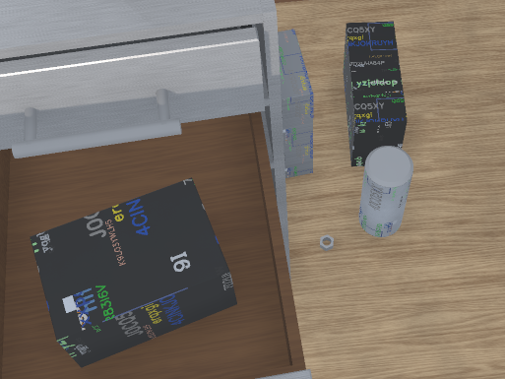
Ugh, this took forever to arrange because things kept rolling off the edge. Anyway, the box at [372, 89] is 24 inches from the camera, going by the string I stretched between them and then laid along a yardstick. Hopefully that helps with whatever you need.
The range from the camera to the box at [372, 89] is 24 inches.
